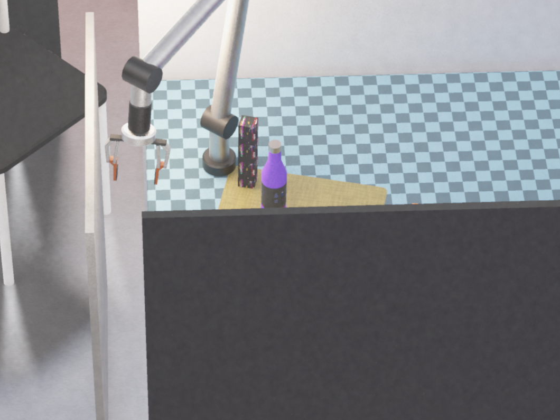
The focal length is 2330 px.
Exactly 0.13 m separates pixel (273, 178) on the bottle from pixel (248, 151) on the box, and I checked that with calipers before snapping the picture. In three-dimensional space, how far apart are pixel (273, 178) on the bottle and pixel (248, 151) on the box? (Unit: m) 0.13 m.
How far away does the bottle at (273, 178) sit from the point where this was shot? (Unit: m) ~5.43 m.
